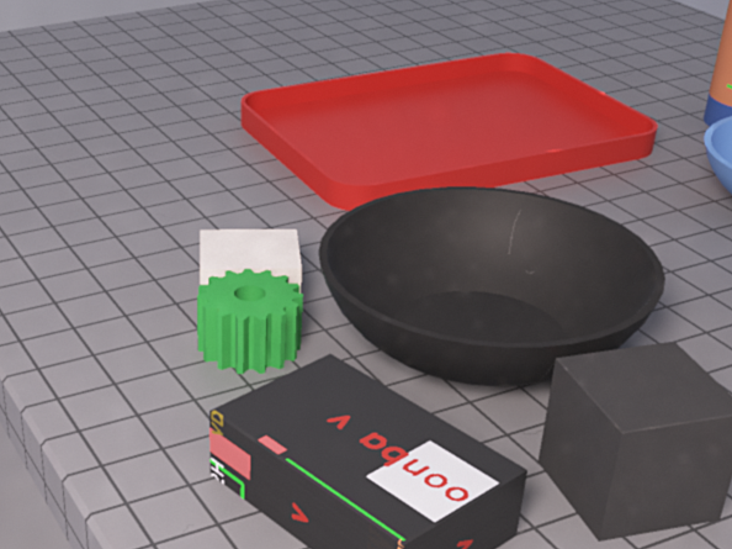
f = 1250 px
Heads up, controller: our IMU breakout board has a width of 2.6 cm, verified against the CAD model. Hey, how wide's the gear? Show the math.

Depth ≈ 47.1 cm
Edges: (197, 320), (301, 320)
Size in the image = 301 - 197 = 104 px
Actual size = depth · size in the image / focal length = 47.1 · 104 / 1250 = 3.9 cm
